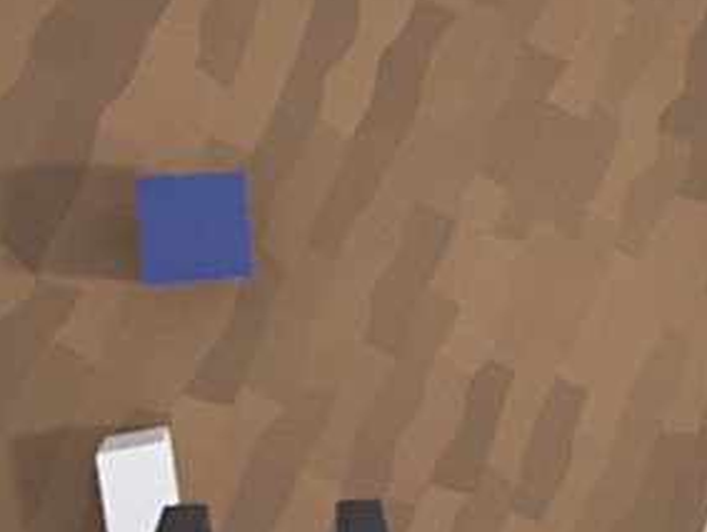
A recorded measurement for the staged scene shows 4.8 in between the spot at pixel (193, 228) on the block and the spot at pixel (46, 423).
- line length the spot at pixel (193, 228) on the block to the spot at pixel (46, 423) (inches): 4.8
